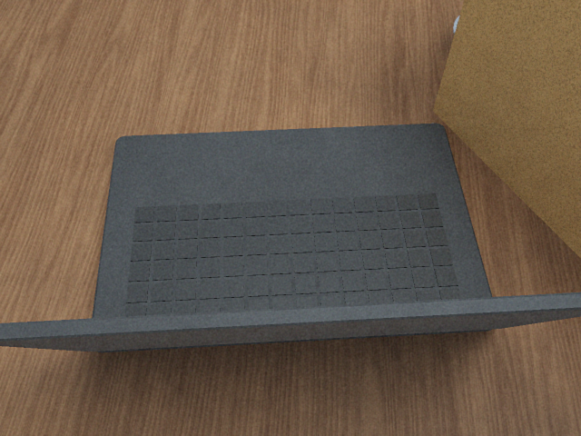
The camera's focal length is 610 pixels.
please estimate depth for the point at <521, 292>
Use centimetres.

49.6 cm

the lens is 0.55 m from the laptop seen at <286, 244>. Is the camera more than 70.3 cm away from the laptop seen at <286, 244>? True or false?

false

